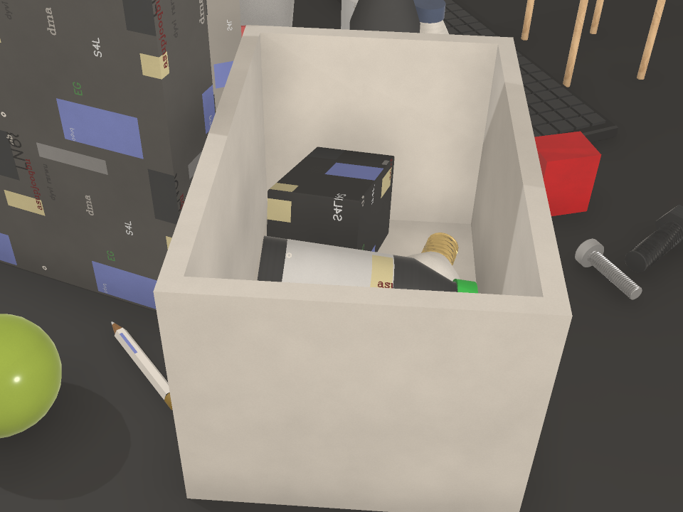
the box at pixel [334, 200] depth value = 56.4 cm
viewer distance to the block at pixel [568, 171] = 71.5 cm
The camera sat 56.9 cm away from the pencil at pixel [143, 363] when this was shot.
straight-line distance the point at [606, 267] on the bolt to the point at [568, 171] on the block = 9.3 cm
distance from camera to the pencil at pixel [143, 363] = 56.9 cm
